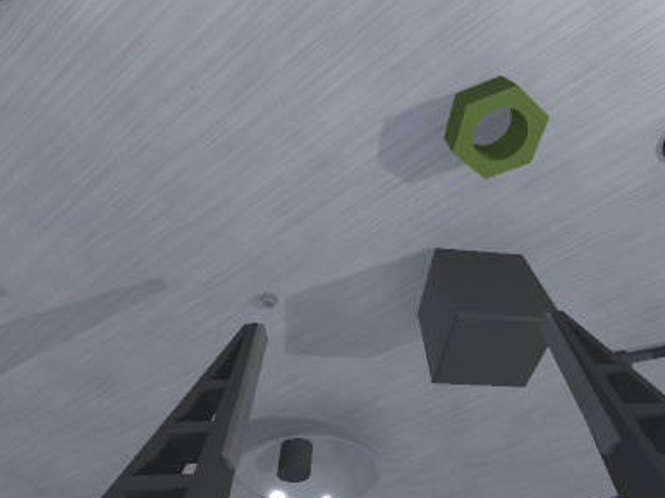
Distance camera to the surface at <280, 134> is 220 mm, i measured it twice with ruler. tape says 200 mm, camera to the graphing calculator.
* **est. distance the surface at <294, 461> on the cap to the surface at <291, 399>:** 67 mm
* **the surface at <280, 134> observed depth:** 220 mm
